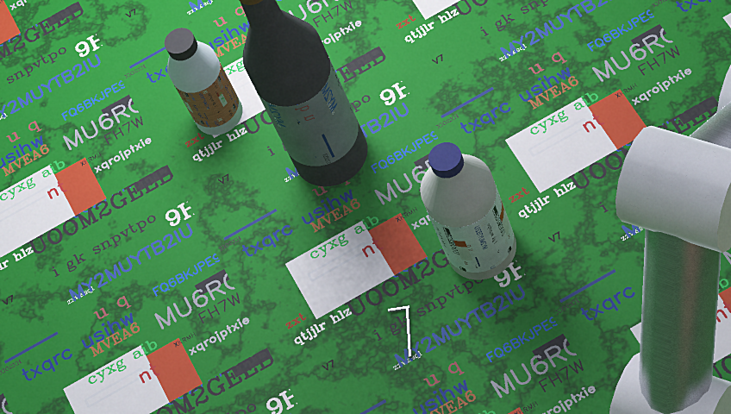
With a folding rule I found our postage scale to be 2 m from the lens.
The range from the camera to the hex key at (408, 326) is 2.19 m.
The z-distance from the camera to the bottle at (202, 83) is 2.28 m.
